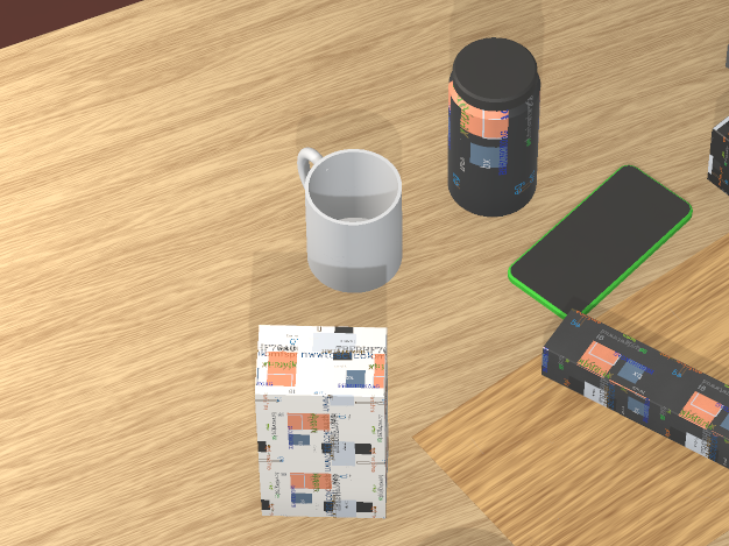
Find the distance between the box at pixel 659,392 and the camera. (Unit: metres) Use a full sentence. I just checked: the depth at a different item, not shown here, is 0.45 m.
The box at pixel 659,392 is at a depth of 2.9 m.
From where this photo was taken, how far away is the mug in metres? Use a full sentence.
In camera coordinates, the mug has a depth of 3.05 m.
